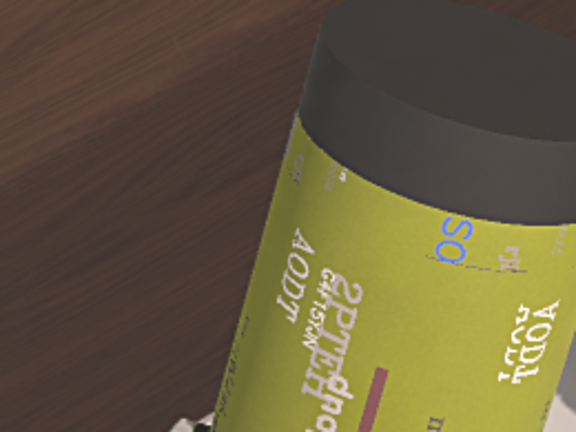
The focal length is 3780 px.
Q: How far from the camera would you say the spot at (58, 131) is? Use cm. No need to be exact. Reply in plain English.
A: 165 cm, roughly.
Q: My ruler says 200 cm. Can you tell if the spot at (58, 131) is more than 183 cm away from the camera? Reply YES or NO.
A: YES
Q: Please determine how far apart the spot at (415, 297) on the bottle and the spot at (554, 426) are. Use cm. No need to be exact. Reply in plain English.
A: It comes to 41 cm.
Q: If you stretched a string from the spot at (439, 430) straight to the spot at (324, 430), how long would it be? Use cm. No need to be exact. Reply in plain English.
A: Straight line: 2 cm.
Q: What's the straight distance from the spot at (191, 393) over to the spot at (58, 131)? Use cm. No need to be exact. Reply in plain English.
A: I get 16 cm.
